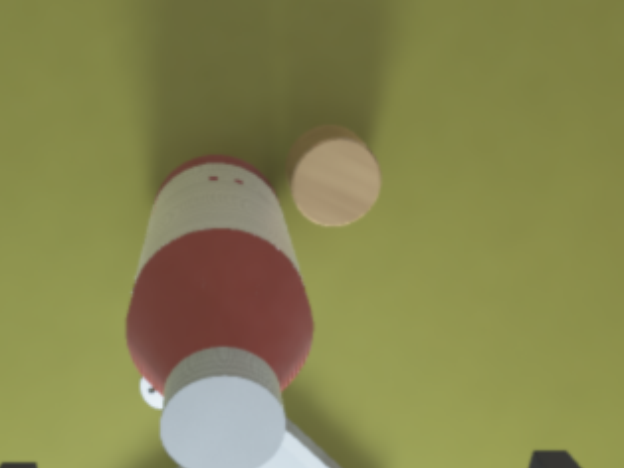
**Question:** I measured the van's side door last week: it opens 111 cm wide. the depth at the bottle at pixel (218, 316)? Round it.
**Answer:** 17 cm

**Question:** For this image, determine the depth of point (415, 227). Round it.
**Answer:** 30 cm

